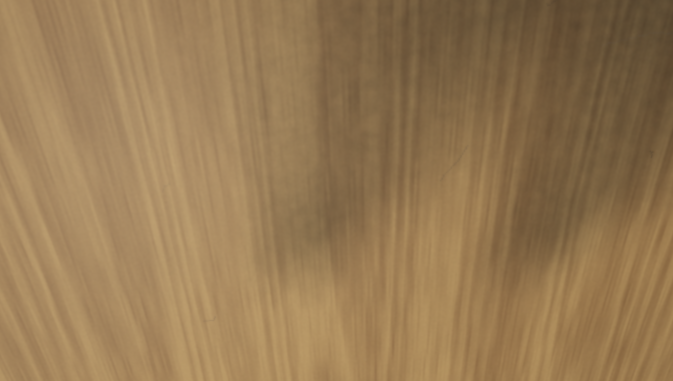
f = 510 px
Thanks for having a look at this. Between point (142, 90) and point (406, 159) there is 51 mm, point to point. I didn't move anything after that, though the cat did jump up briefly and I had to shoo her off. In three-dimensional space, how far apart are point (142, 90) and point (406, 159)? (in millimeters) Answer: It comes to 51 mm.
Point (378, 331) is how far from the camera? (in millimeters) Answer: Depth: 122 mm.
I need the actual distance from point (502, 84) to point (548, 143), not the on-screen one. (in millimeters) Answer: It comes to 17 mm.
